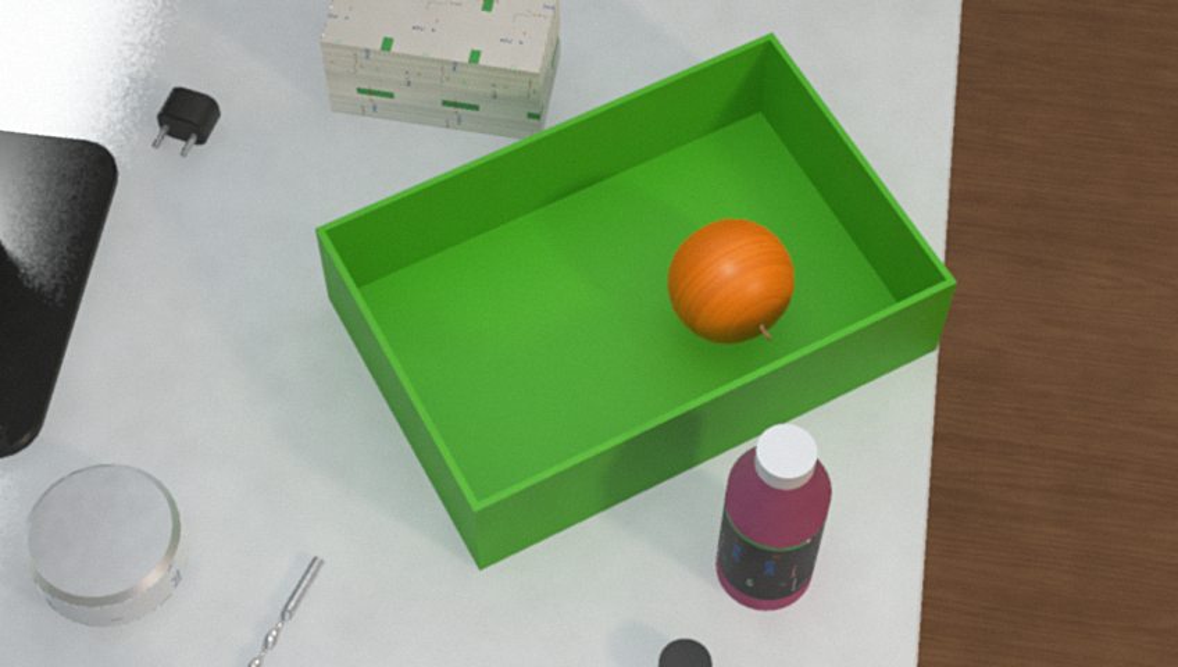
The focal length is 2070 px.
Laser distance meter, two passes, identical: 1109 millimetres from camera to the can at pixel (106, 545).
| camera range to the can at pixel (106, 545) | 1109 millimetres |
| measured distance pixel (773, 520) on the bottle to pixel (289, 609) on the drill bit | 272 millimetres |
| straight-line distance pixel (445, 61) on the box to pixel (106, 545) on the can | 349 millimetres |
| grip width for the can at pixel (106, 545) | 83 millimetres |
